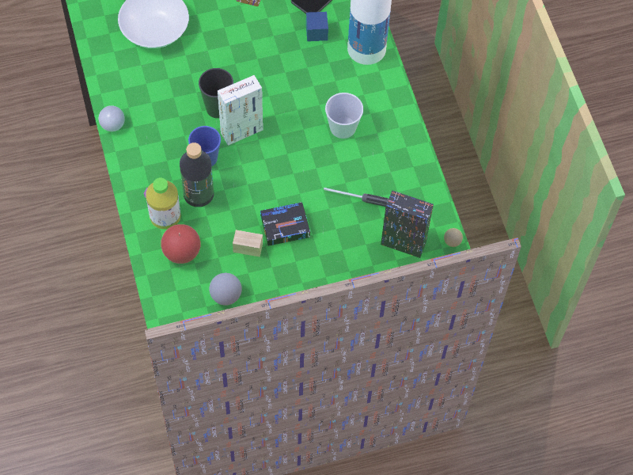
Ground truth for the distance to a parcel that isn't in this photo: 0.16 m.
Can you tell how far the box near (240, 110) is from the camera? That's 3.07 m.
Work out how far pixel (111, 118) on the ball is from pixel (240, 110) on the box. Just about 0.29 m.
